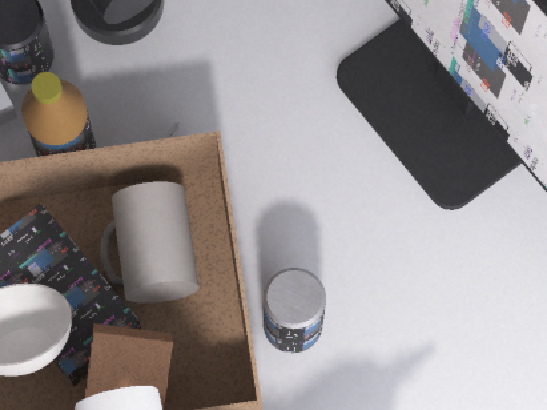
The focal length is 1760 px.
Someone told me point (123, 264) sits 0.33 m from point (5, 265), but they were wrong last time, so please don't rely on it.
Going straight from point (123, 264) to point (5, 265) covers 0.13 m.
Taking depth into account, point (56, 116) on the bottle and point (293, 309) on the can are 0.32 m apart.
